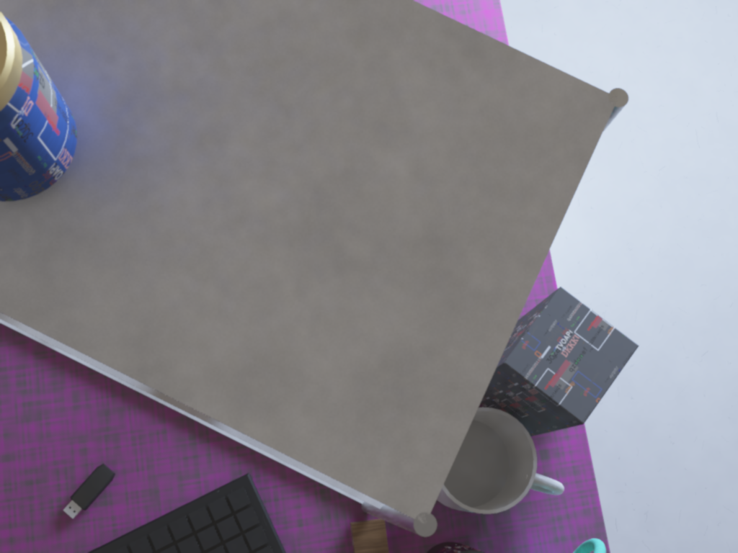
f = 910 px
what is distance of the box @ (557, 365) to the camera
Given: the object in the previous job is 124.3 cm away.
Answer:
~69.1 cm
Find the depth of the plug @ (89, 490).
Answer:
~82.4 cm
